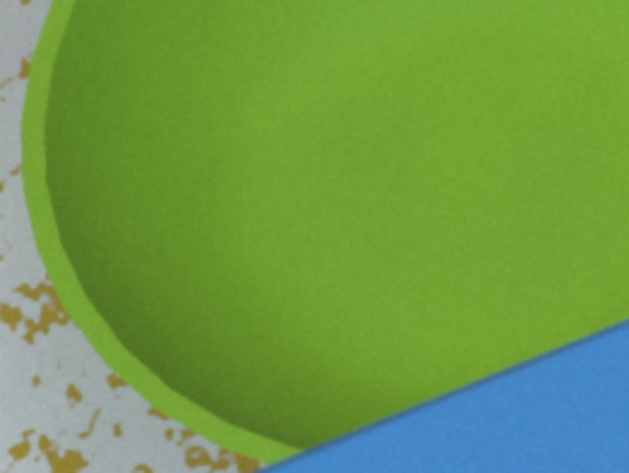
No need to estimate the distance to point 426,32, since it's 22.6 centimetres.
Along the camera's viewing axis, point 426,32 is 22.6 centimetres out.
